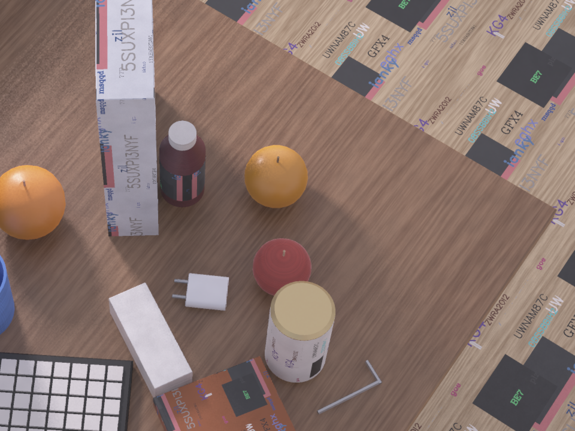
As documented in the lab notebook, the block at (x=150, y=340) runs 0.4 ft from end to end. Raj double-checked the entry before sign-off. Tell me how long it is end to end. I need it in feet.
0.4
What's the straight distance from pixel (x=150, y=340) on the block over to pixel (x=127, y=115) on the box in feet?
0.9
